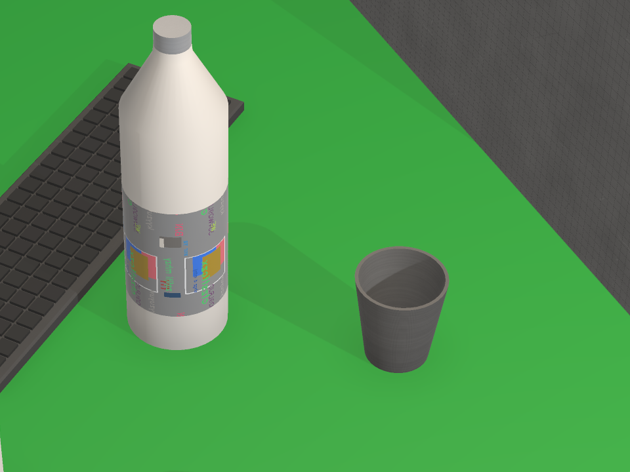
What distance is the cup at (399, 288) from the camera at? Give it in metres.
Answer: 1.84
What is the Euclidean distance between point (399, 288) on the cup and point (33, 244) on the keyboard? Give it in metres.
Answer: 0.33
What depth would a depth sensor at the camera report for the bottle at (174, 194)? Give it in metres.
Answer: 1.73
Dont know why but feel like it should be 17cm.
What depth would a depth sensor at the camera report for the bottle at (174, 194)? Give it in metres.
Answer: 1.73
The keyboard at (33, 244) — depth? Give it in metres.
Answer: 1.92
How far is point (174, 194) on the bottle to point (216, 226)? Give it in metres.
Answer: 0.06
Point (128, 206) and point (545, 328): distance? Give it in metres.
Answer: 0.39
